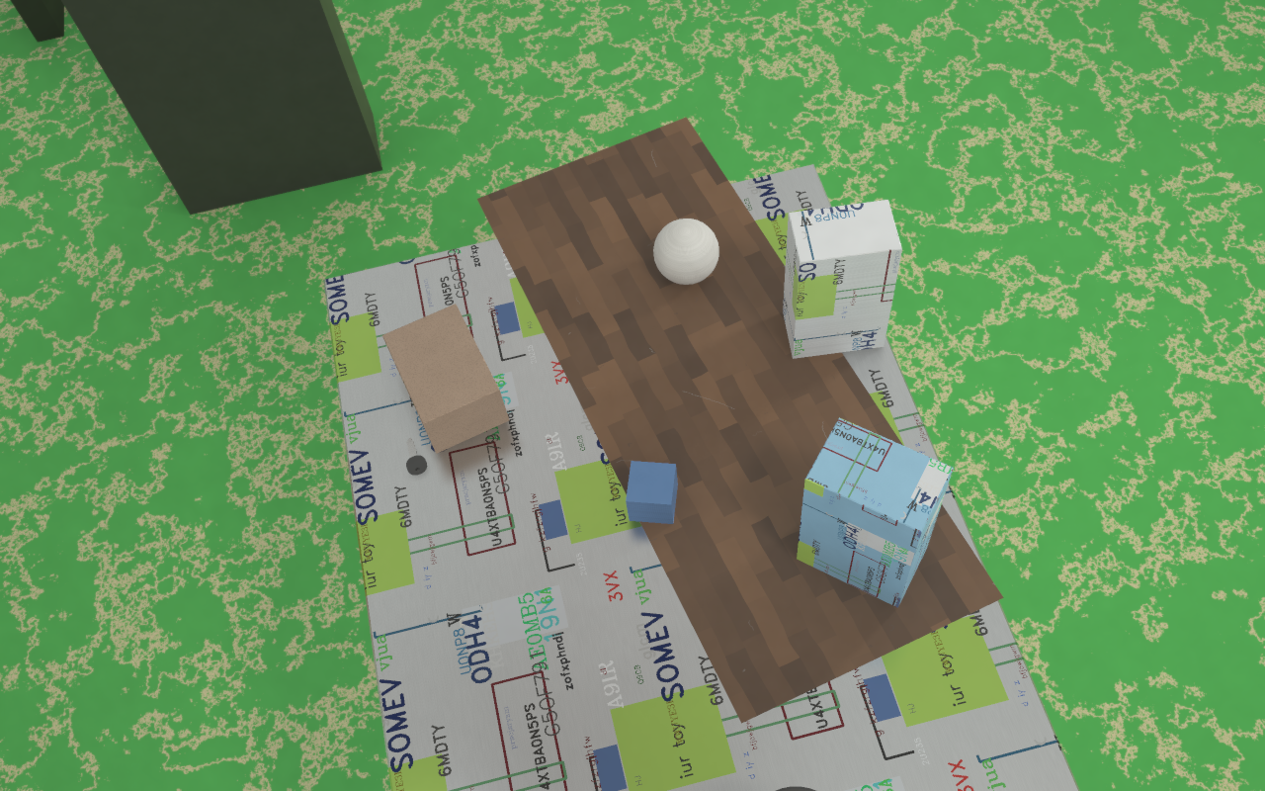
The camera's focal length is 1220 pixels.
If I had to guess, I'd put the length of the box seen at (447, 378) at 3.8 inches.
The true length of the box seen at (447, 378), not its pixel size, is 4.9 inches.
